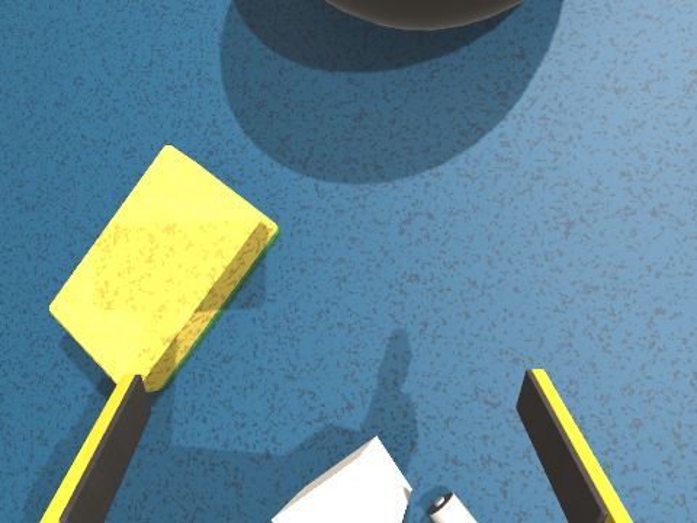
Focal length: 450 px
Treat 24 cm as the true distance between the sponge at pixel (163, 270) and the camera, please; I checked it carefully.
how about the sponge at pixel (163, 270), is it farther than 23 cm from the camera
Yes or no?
yes

